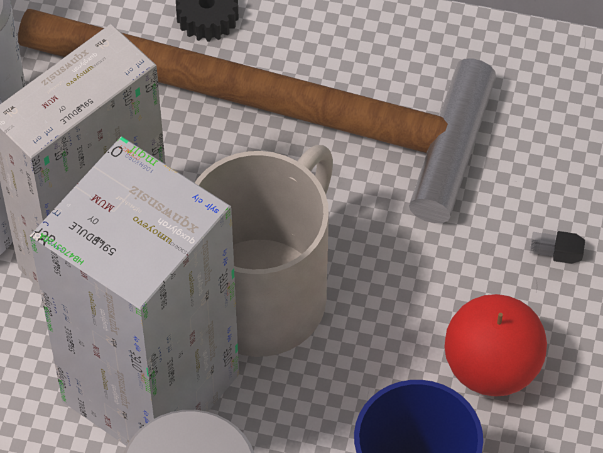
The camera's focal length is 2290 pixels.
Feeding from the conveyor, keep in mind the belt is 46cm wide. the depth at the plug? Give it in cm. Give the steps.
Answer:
True size ~ 1.9 cm
Edge pixels: (555, 261), (559, 230)
Size in pixels = sqrt((559 - 555)**2 + (261 - 230)**2) = 31 px
Distance = focal length * true size / size in pixels = 2290 * 1.9 / 31 = 140.4 cm
